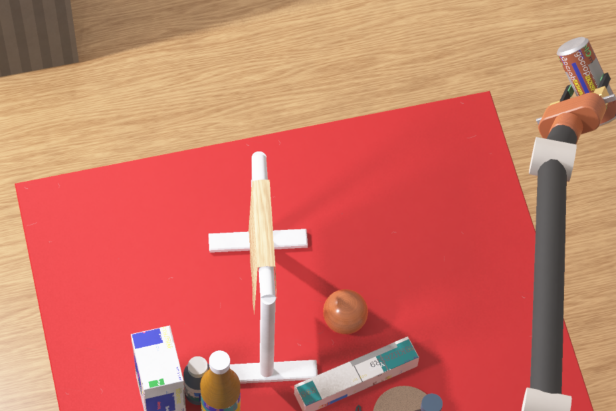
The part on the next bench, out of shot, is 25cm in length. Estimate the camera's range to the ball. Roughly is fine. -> 320cm.
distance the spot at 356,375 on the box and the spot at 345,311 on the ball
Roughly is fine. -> 10cm.
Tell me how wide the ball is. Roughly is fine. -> 7cm.
